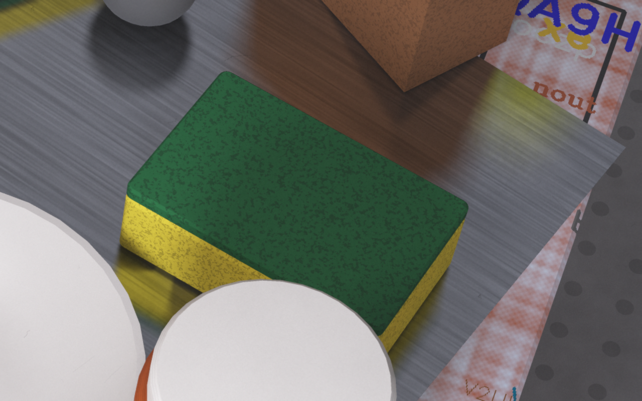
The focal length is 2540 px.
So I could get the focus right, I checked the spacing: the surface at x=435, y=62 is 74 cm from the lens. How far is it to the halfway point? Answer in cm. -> 37 cm.
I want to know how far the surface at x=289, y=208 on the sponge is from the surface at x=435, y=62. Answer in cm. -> 8.7 cm.
